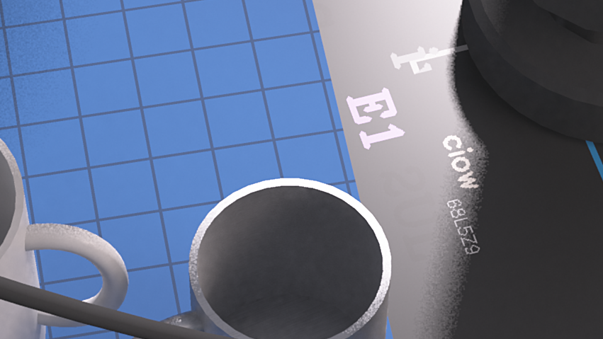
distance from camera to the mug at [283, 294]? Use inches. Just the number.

37.9

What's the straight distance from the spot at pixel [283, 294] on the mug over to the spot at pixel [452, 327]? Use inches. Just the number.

2.8

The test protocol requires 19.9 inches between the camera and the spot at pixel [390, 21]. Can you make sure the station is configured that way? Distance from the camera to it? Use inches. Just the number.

41.1

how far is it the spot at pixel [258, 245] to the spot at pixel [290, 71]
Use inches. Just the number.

5

